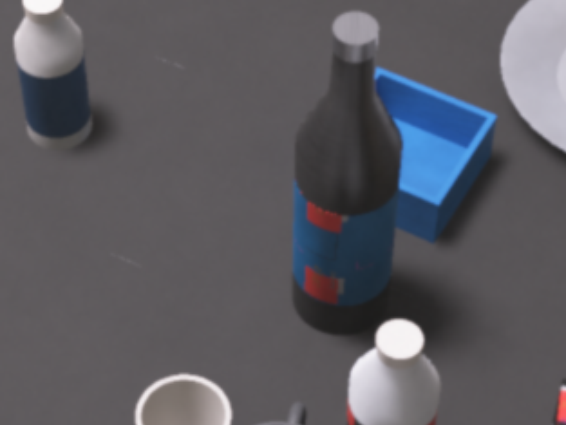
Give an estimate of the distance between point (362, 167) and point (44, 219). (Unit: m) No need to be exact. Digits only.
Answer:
0.3
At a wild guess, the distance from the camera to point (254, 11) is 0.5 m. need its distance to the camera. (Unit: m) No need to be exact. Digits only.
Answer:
1.6
